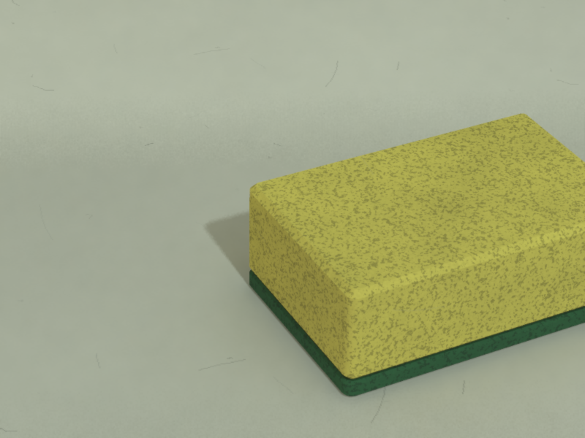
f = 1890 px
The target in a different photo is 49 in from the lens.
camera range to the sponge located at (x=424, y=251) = 22.3 in.
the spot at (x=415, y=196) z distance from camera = 23.3 in.
